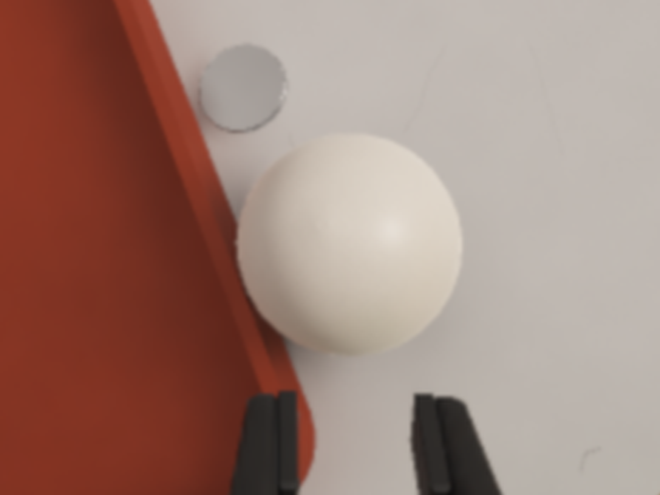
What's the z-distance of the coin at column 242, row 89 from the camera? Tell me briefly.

Around 9.2 inches.

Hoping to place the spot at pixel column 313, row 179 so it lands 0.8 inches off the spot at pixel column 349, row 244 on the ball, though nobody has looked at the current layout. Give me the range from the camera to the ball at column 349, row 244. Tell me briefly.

Estimated at 7.2 inches.

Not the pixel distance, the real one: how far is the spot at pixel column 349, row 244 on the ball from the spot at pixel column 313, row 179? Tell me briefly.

It's about 0.6 inches.

